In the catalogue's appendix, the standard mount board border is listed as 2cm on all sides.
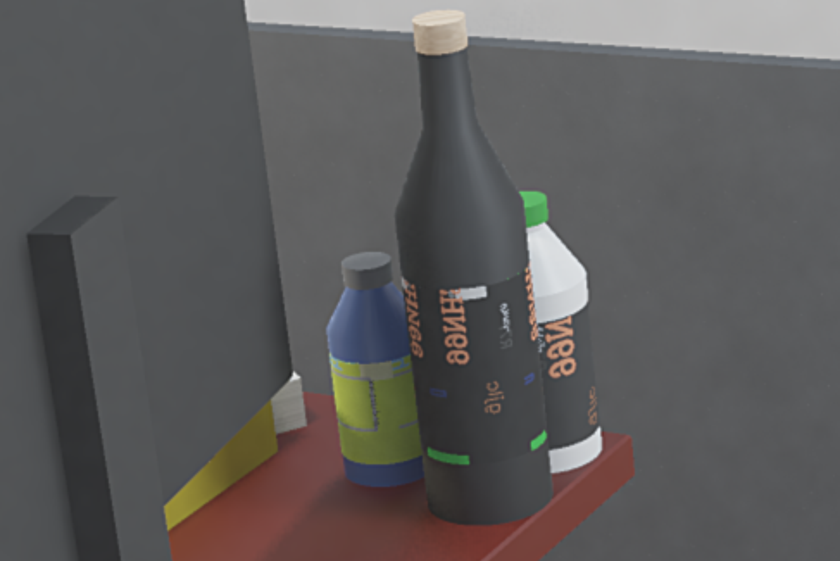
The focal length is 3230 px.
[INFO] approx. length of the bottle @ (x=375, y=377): 14cm
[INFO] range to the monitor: 164cm
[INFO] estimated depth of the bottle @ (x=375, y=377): 195cm
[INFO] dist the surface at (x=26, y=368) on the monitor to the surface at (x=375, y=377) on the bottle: 36cm
